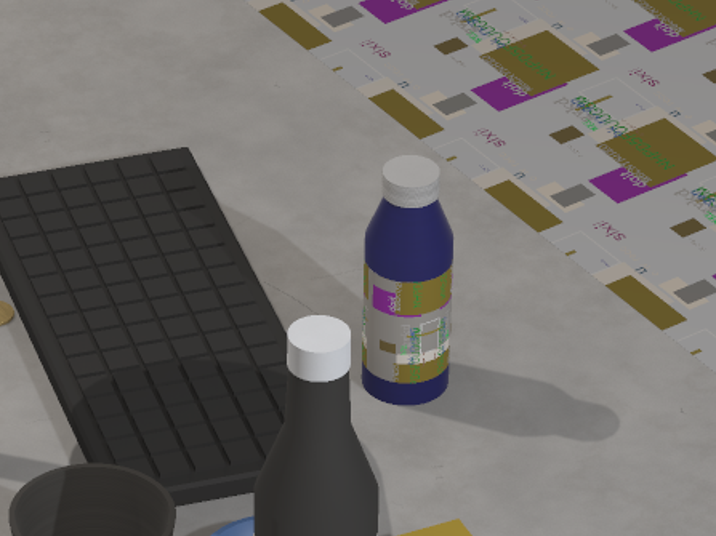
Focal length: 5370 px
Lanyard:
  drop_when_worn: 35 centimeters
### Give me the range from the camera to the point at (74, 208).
297 centimeters.

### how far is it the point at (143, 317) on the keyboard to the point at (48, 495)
24 centimeters.

